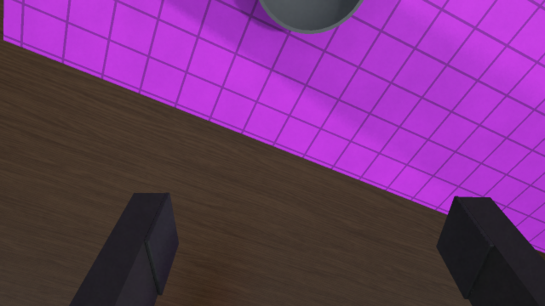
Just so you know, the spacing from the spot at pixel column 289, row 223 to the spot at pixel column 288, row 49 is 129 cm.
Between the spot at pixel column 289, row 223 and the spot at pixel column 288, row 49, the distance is 129 cm.
